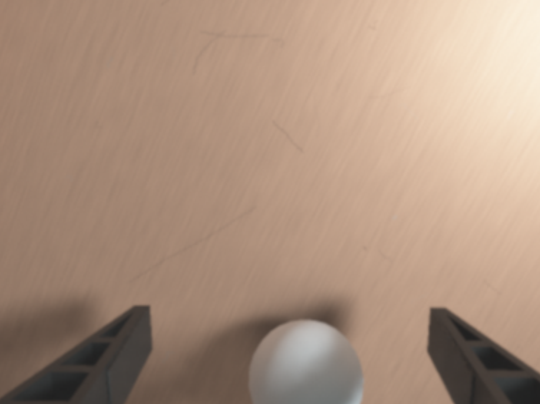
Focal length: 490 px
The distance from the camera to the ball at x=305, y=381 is 164mm.
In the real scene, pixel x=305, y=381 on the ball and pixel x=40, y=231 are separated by 120mm, point to point.
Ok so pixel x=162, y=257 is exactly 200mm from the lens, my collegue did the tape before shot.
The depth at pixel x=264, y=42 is 180mm.
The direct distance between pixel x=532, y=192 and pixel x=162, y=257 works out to 149mm.
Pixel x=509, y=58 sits 178mm from the camera.
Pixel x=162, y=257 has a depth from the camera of 200mm.
